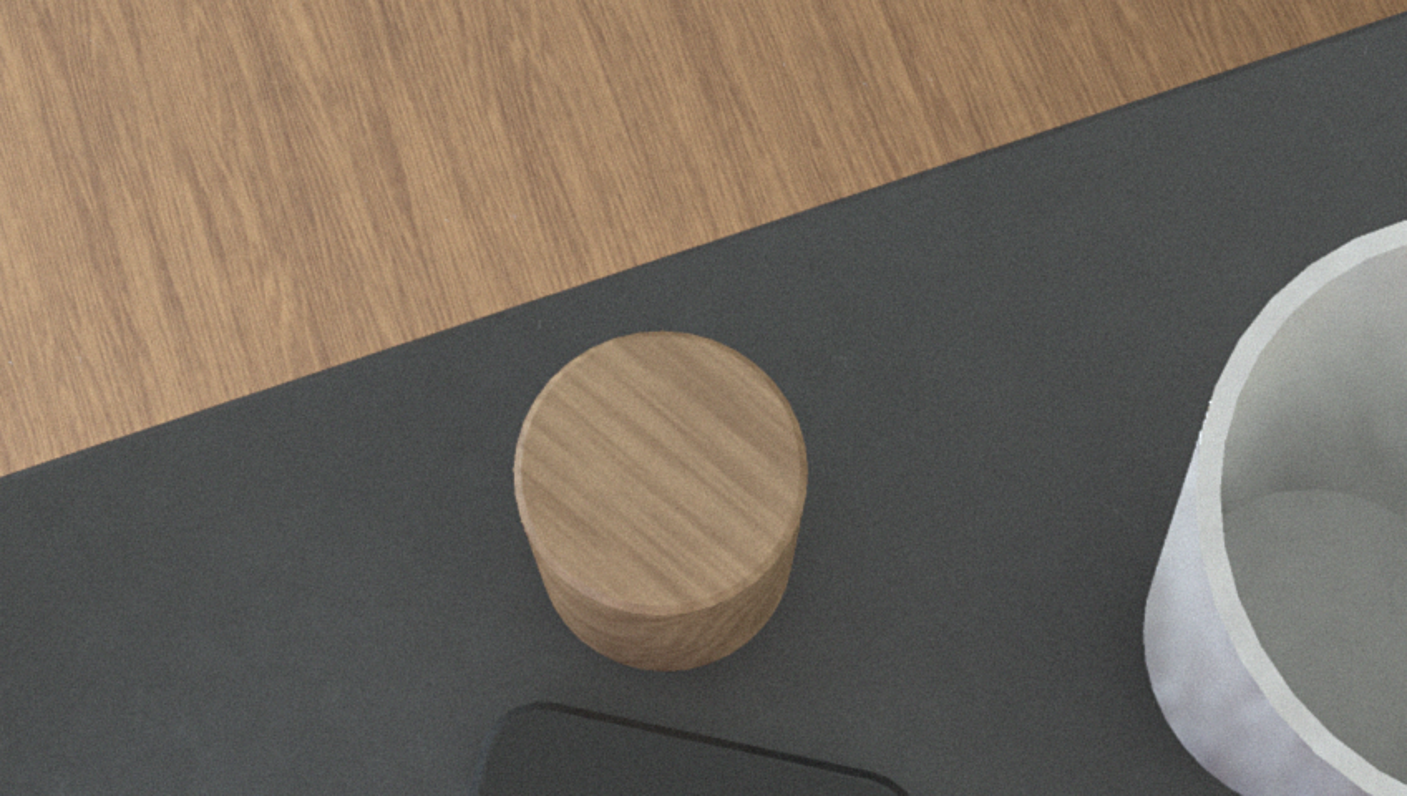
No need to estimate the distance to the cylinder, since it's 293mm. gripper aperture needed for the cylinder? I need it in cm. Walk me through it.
Depth = 29.3 cm (your figure)
Edge pixels: (518, 501), (803, 501)
Size in pixels = 803 - 518 = 285 px
Focal length ≈ 2060 px
True size = depth · size in pixels / focal length = 29.3 · 285 / 2060 = 4.1 cm
